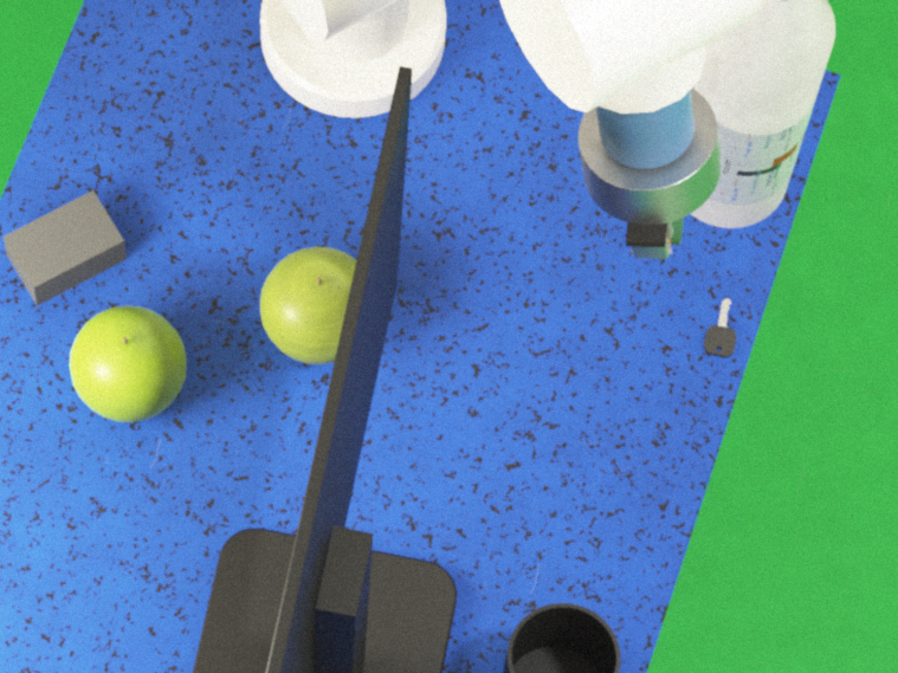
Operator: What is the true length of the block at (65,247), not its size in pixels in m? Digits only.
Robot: 0.08
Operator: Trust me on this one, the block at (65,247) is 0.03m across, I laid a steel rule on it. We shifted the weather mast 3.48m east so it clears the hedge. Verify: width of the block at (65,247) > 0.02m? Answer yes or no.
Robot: yes
